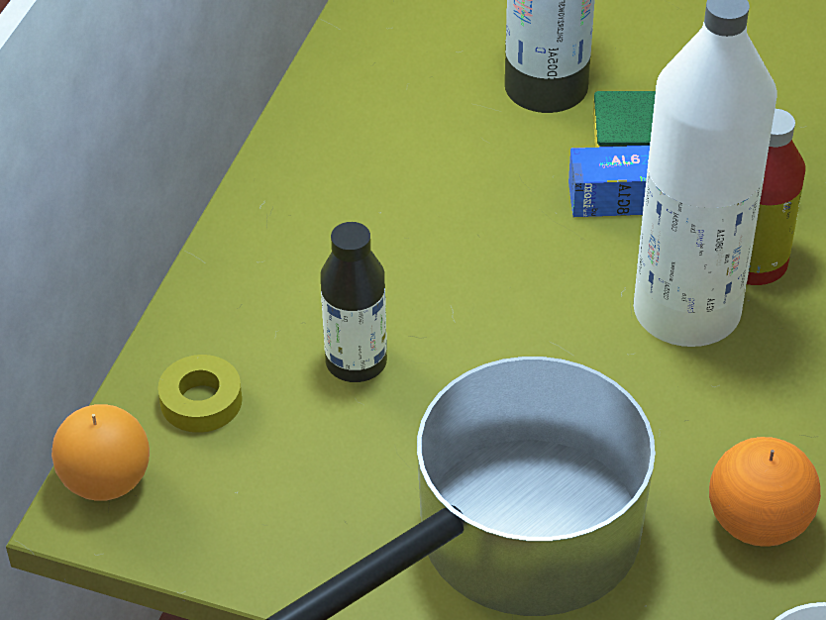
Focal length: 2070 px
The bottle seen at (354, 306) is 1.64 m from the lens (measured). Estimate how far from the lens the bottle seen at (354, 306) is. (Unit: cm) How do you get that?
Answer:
Distance from the camera: about 164.0 cm (your figure)
So the depth is 164.0 cm.
